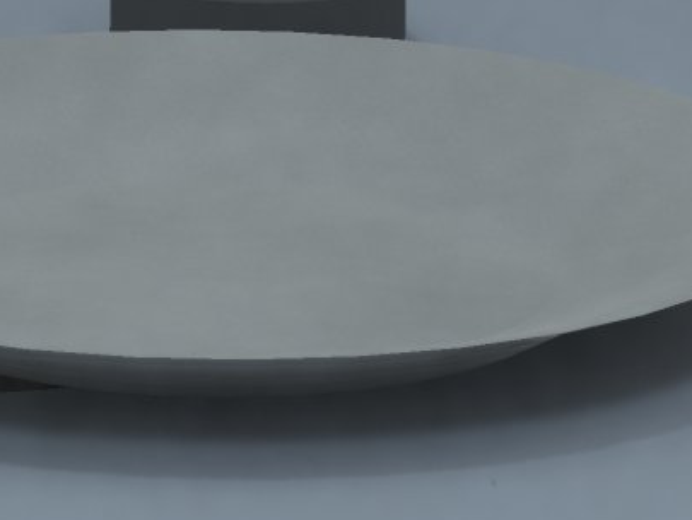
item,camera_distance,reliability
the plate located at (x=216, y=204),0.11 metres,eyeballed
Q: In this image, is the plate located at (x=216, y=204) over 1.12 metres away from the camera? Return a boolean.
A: true
